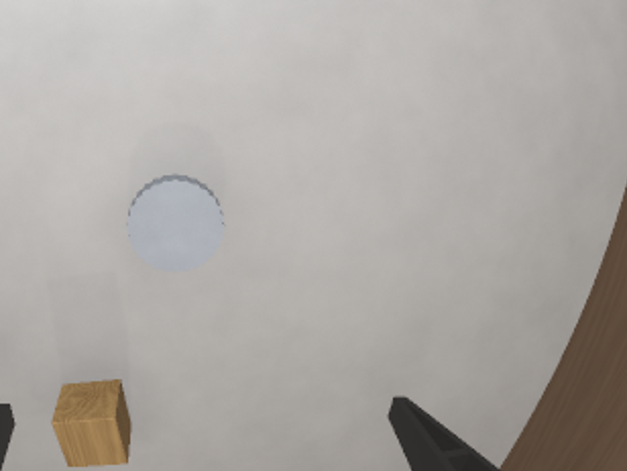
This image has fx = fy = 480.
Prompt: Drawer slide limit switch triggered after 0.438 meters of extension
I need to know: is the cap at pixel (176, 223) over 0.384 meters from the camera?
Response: No.

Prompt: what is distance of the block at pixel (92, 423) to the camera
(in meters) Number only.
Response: 0.266

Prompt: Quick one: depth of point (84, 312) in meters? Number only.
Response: 0.286

